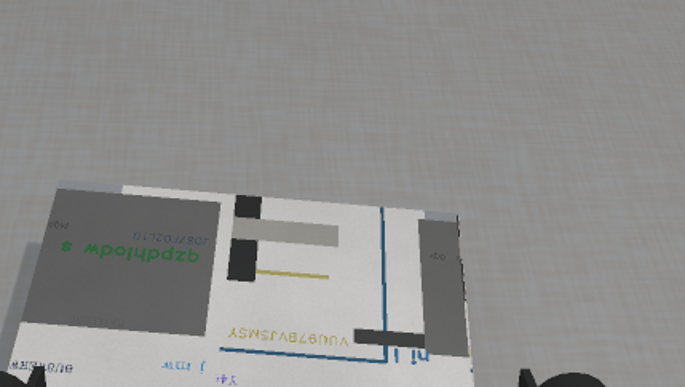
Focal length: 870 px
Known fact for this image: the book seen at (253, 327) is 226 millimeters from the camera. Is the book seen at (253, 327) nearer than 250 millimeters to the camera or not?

Yes.

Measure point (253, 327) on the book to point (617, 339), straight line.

~117 millimeters.

